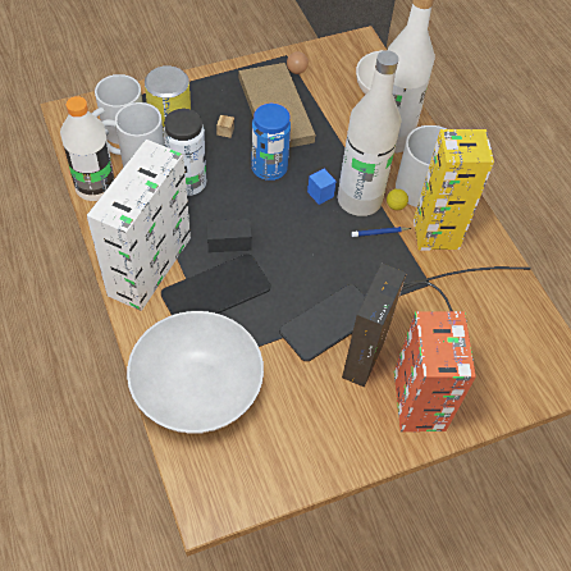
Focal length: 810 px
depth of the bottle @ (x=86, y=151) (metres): 1.25
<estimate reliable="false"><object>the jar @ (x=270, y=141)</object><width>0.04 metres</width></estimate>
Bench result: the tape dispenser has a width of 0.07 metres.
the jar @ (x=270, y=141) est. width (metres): 0.06
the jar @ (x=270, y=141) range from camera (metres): 1.3
